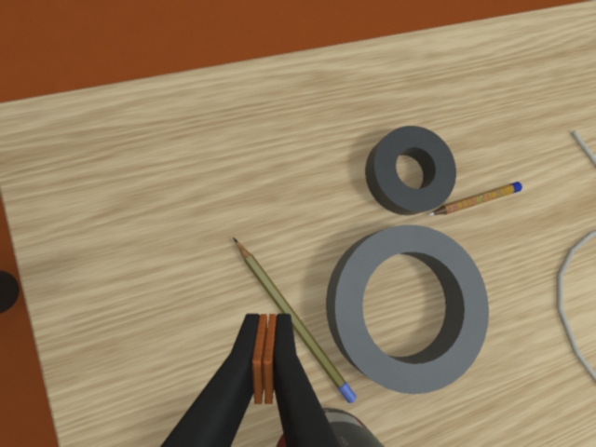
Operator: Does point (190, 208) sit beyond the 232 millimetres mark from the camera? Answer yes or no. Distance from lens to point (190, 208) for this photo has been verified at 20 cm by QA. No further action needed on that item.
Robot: no
